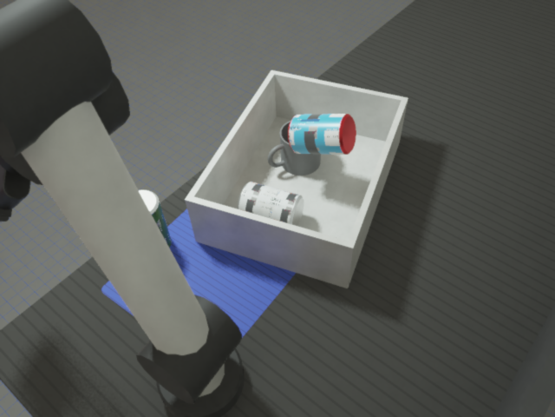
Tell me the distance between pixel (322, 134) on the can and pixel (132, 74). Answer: About 2.191 m
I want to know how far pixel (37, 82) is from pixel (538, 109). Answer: About 1.132 m
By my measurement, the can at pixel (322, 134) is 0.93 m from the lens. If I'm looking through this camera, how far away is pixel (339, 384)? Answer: About 0.798 m
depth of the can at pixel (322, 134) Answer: 0.93 m
